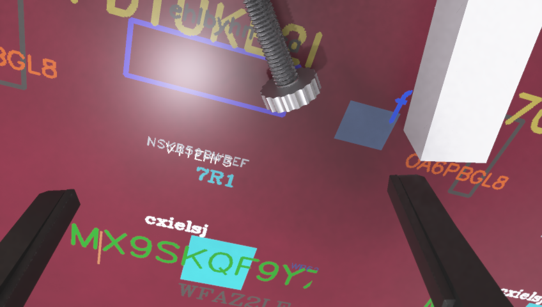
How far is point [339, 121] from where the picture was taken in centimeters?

30 centimetres

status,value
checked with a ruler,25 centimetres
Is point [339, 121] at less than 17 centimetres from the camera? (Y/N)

N

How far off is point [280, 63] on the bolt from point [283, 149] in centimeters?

7 centimetres

